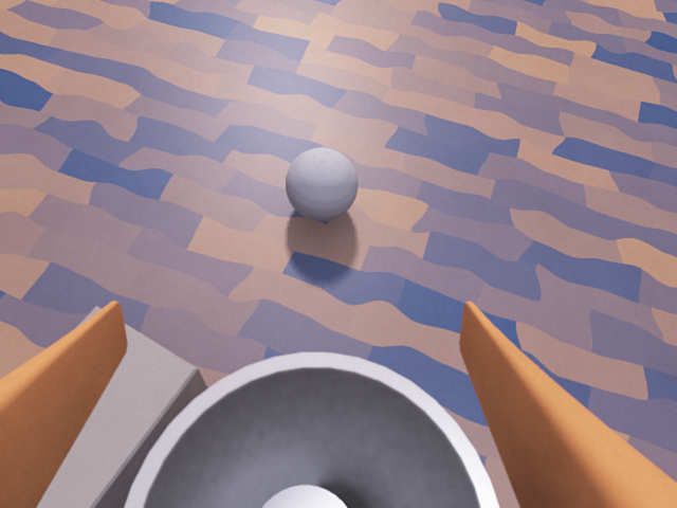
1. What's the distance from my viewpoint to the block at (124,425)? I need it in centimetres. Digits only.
16.7
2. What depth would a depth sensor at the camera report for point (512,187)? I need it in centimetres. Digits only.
27.5
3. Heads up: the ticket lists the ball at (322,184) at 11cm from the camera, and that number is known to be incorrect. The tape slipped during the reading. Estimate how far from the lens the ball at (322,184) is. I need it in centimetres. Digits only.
22.5
